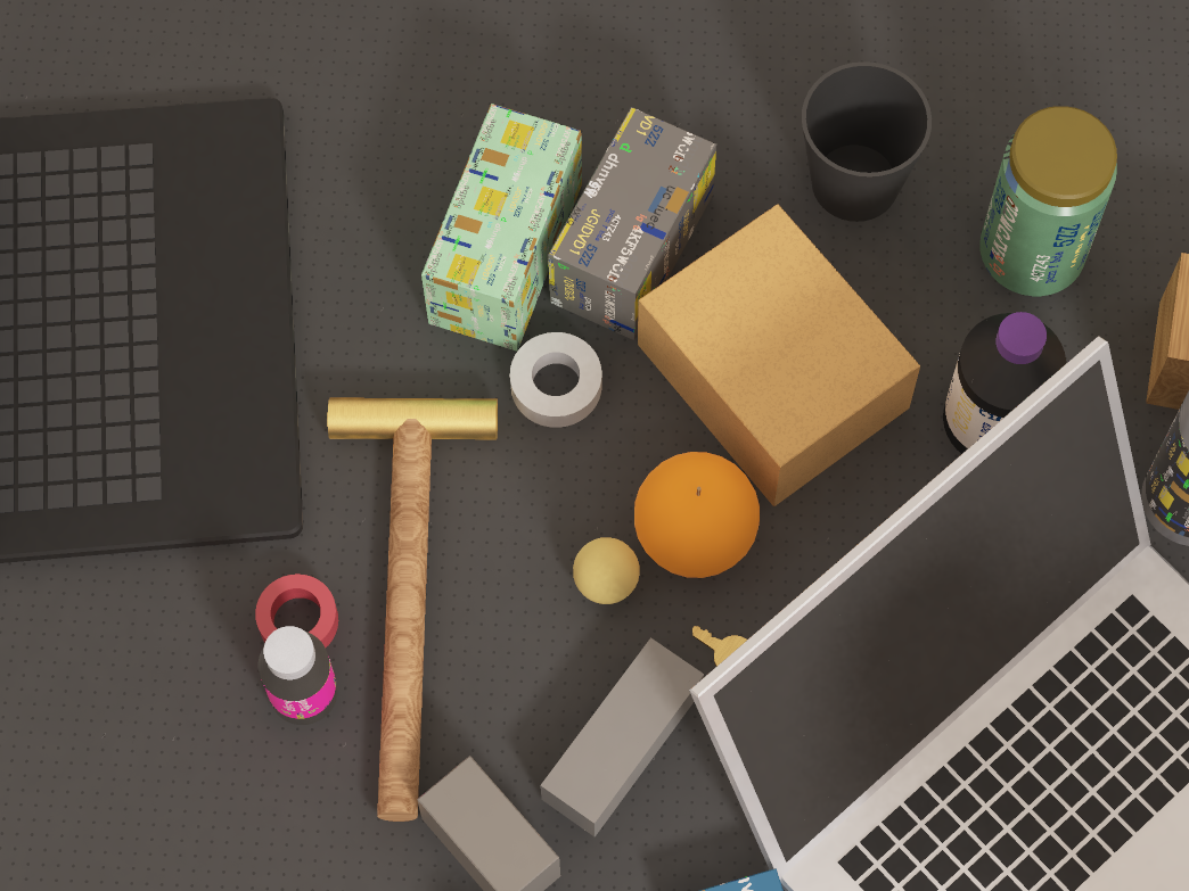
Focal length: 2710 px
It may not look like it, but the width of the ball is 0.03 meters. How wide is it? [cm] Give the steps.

Real span ≈ 3.0 cm (as stated)
Answer: 3.0 cm
